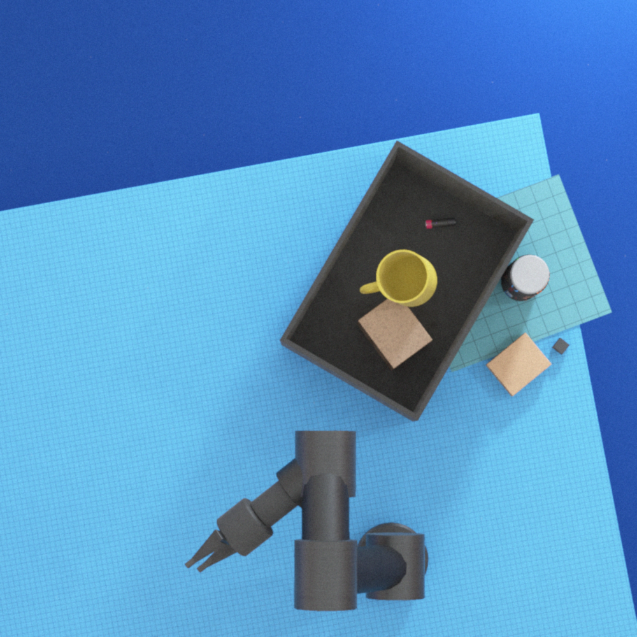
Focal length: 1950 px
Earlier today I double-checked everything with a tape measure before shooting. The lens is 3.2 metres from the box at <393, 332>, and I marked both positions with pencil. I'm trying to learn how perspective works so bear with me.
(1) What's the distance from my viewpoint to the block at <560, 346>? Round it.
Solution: approx. 3.3 metres
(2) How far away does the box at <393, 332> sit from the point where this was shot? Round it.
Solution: 3.2 metres
